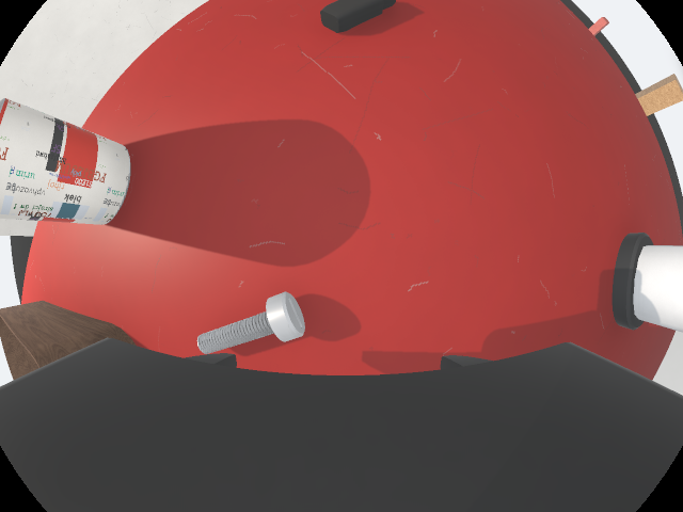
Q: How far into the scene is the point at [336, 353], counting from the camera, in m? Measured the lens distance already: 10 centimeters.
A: 0.1 meters
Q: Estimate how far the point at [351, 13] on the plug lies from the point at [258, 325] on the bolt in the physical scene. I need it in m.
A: 0.156 meters
